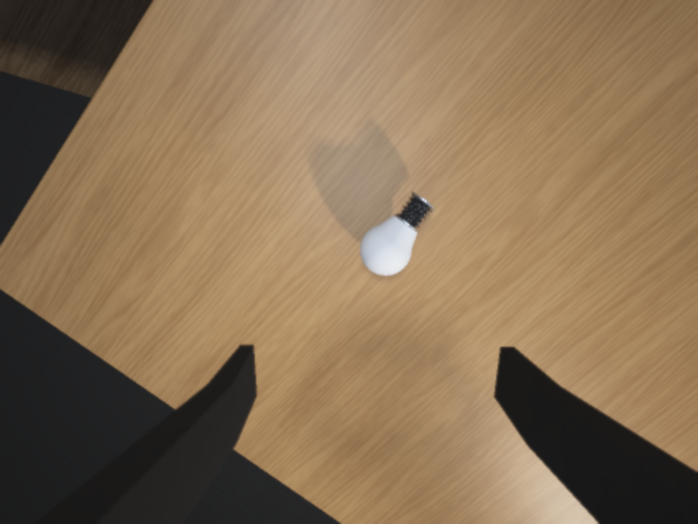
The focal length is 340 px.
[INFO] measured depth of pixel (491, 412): 243 millimetres
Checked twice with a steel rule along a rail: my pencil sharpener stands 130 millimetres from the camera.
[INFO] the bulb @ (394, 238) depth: 185 millimetres
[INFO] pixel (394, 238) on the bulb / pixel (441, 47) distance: 108 millimetres
